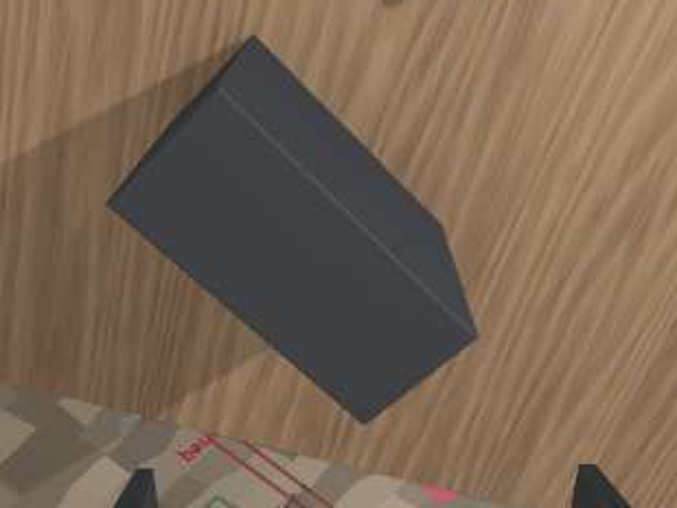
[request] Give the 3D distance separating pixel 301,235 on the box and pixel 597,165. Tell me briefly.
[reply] 138 millimeters or so.
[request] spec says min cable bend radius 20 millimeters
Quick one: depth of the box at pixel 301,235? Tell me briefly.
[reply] Approximately 203 millimeters.
